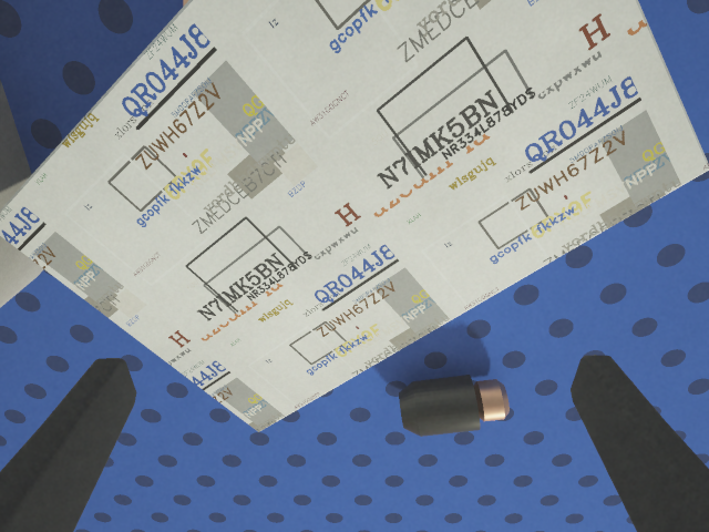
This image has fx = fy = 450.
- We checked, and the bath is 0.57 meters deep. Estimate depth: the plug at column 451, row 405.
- The camera depth at the plug at column 451, row 405 is 0.195 meters.
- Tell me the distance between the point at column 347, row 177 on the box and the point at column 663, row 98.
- A string stretched from the point at column 347, row 177 on the box to the point at column 663, row 98 would measure 0.086 meters.
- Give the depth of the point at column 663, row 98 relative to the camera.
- The camera depth at the point at column 663, row 98 is 0.119 meters.
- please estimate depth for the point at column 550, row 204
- The range from the camera to the point at column 550, row 204 is 0.135 meters.
